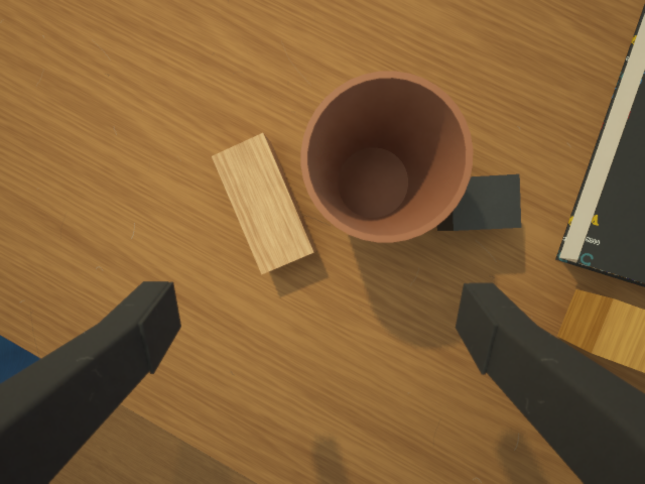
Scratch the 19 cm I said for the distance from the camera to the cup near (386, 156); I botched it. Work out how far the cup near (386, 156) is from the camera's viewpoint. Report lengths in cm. 23.5 cm.
